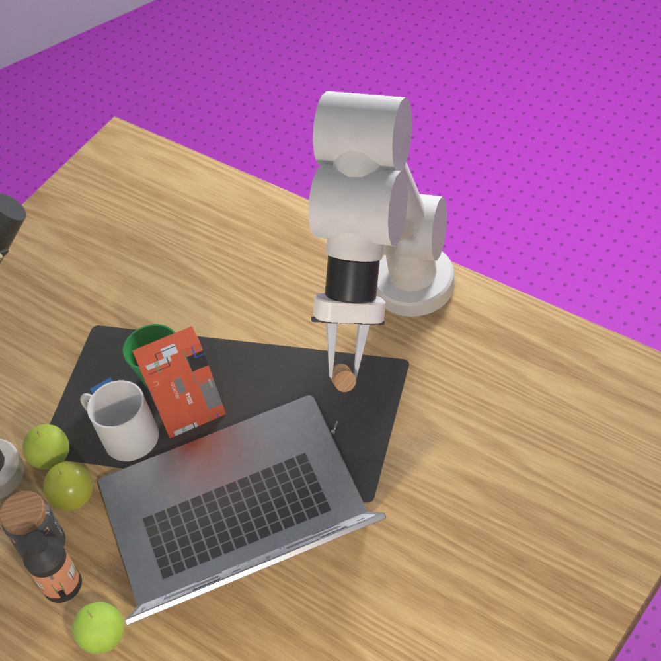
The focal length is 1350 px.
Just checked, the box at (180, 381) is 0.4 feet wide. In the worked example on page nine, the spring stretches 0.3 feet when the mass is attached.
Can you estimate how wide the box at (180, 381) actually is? 0.4 feet.
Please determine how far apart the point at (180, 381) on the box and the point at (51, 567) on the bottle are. 1.4 feet.
